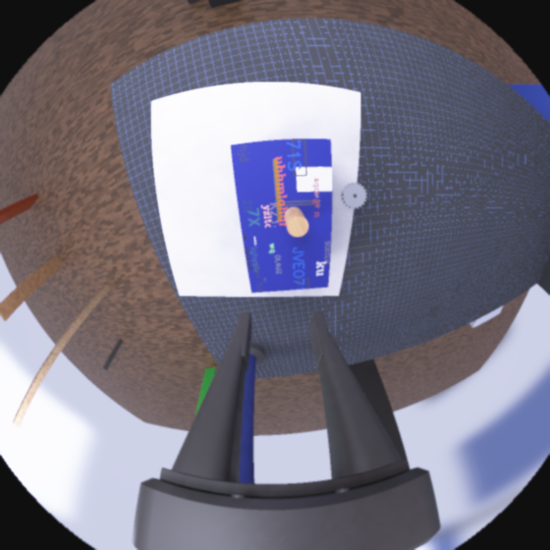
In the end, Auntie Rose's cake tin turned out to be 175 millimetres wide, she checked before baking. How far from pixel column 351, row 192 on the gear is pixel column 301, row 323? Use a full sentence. The vector from pixel column 351, row 192 on the gear to pixel column 301, row 323 has a length of 324 millimetres.
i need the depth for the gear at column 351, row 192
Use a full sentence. The gear at column 351, row 192 has a depth from the camera of 323 millimetres.
